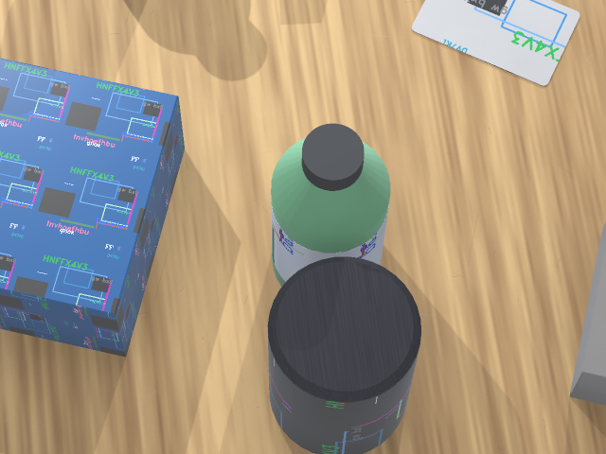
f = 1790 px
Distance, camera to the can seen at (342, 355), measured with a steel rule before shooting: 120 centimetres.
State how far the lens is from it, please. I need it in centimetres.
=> 120
